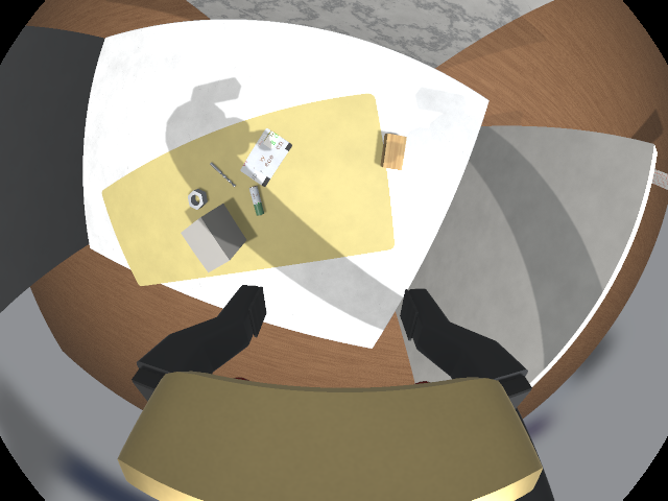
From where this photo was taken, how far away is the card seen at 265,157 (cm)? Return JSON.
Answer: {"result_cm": 36}
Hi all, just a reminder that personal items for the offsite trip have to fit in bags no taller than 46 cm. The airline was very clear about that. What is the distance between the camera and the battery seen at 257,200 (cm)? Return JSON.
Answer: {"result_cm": 38}
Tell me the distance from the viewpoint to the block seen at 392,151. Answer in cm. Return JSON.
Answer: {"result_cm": 33}
